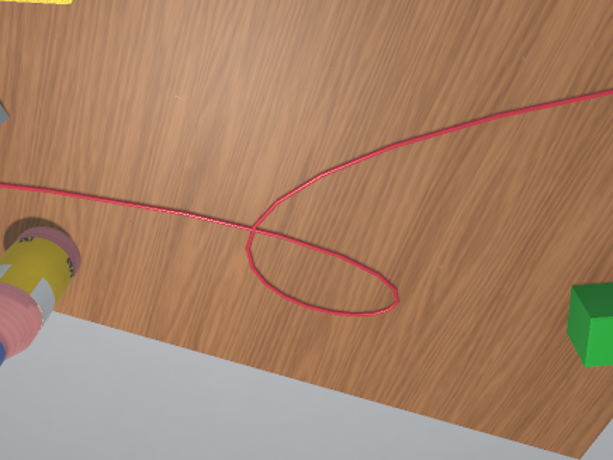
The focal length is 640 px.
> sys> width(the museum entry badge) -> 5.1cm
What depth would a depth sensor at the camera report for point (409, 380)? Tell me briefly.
Roughly 48.5cm from the viewpoint.
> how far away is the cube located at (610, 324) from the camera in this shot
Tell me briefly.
Roughly 40.7cm from the viewpoint.
